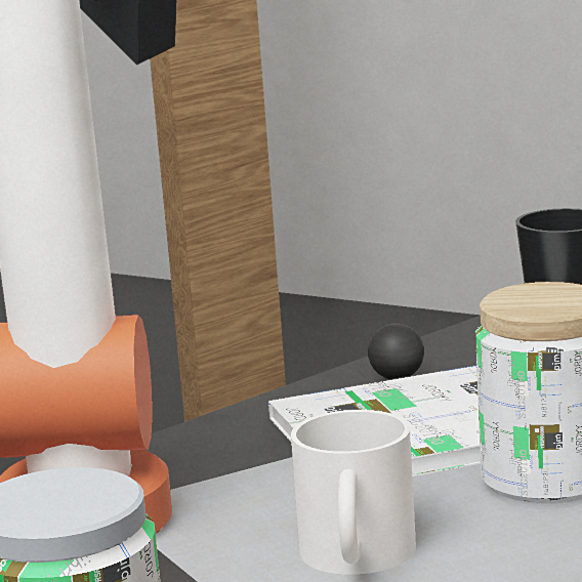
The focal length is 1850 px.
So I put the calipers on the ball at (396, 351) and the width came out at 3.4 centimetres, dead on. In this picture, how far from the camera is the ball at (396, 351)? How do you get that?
Actual size = 3.4 cm (as stated)
Opposite edges: (368, 351), (423, 351)
Size in the image = 423 − 368 = 55 px
Distance = focal length × actual size / size in the image = 1850 × 3.4 / 55 = 114.4 cm
